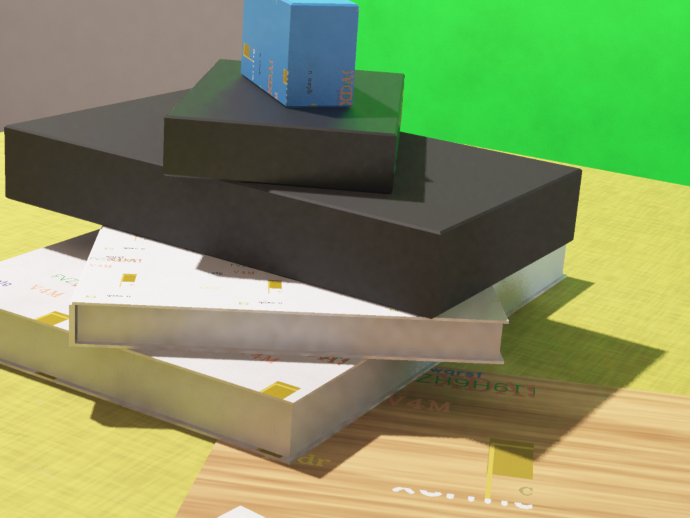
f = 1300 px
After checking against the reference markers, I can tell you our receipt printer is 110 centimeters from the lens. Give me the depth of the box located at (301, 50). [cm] Looks like 47.6 centimeters.
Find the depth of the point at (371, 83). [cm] It's 53.9 centimeters away.
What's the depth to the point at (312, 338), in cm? Roughly 43.6 centimeters from the viewpoint.
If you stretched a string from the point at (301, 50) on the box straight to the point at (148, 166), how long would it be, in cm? It comes to 7.1 centimeters.
